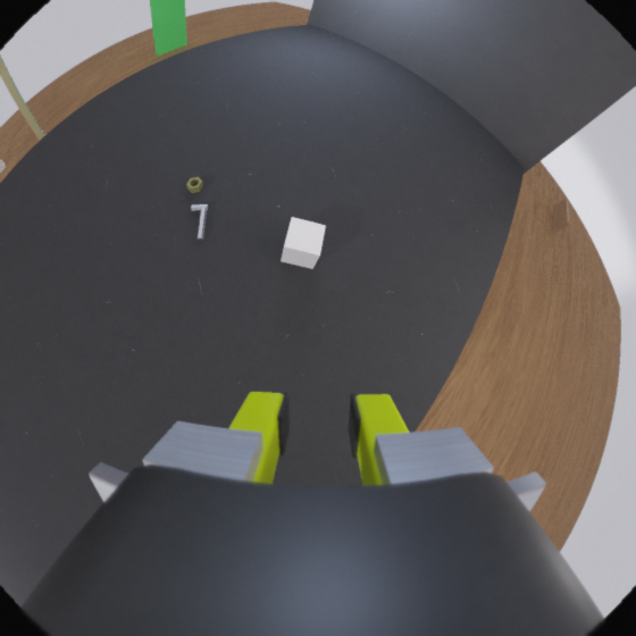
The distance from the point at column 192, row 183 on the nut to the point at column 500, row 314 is 67.4 inches.
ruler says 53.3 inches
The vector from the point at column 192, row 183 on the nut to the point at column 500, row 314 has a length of 53.3 inches.
